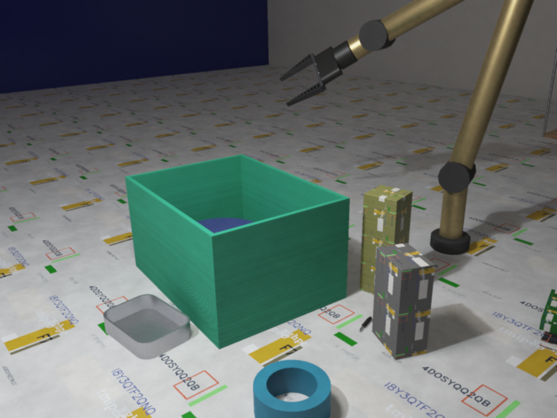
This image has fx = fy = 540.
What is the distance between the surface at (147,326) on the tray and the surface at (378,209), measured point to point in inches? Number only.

19.6

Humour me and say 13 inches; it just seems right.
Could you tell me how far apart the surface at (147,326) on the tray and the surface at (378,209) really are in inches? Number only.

19.6

